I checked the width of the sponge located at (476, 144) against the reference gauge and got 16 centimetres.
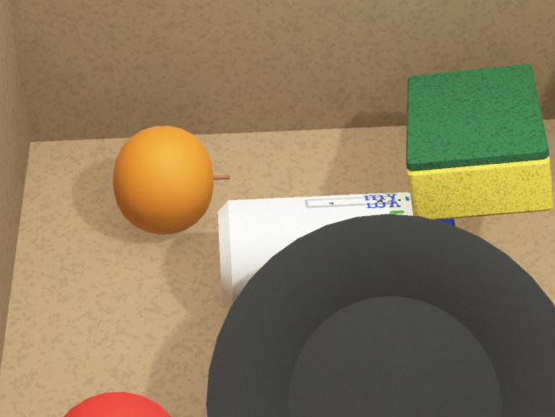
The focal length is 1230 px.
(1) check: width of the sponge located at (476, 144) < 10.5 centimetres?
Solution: no
